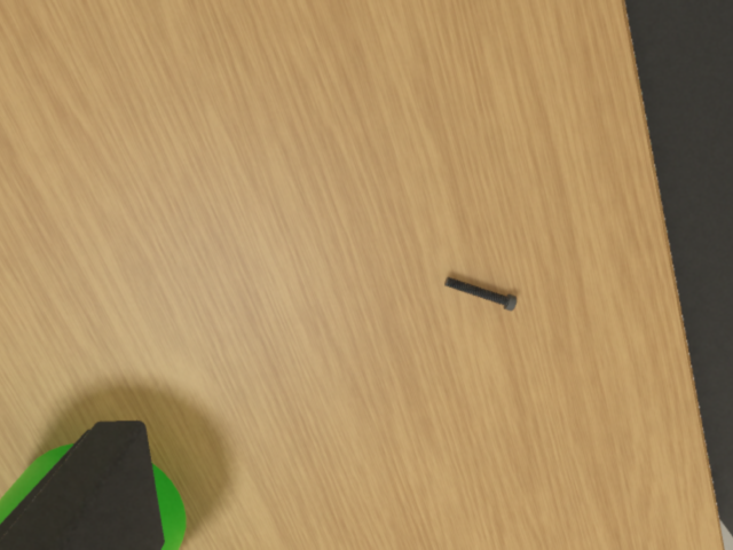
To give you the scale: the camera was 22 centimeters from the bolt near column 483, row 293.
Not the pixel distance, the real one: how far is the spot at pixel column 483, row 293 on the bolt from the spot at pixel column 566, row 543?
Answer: It comes to 12.2 centimeters.
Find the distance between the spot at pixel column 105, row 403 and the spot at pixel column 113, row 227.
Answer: 7.2 centimeters
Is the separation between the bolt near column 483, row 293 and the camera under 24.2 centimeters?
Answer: yep
